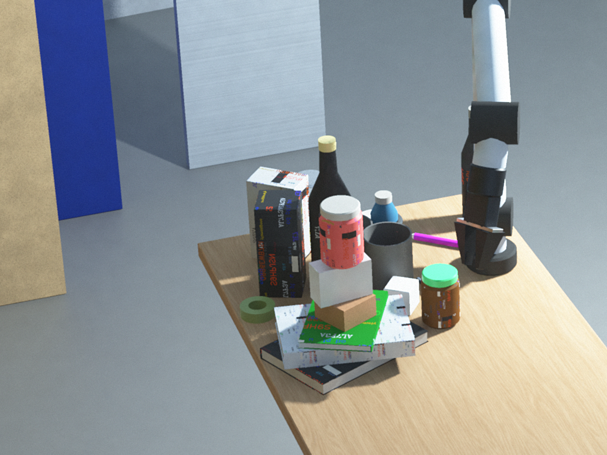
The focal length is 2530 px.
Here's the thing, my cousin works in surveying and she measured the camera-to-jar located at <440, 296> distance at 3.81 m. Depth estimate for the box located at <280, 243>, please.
Depth: 3.9 m.

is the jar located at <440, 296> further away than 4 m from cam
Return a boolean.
false

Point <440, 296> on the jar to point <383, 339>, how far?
It comes to 0.13 m.

